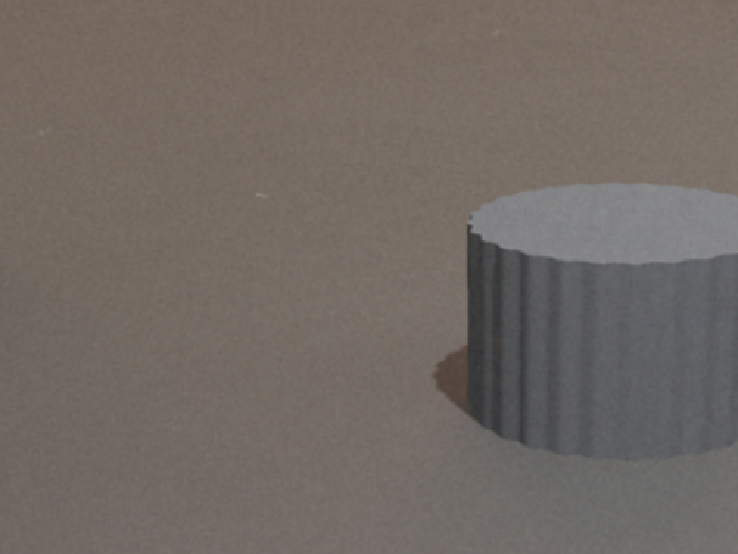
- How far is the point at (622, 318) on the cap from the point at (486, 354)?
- ~2cm.
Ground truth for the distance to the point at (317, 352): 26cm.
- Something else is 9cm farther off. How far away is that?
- 35cm.
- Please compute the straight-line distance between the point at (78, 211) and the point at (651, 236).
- ~14.1cm.
